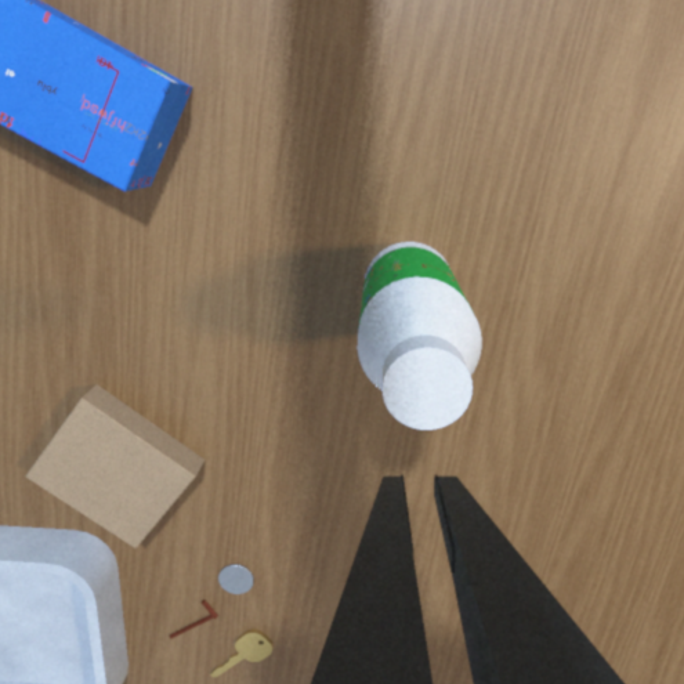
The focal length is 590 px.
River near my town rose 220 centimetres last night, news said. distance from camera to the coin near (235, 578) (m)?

Estimated at 0.405 m.

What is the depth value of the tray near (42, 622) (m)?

The depth is 0.427 m.

